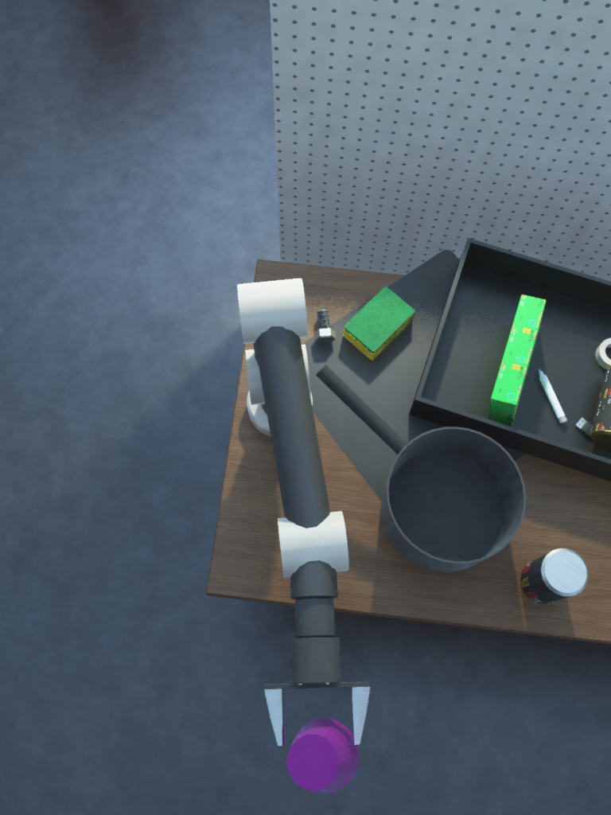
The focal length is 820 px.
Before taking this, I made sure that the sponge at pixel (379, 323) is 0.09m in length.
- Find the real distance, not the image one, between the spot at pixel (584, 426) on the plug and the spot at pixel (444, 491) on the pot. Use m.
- 0.21m
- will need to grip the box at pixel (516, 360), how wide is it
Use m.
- 0.03m
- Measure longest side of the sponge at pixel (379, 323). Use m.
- 0.09m
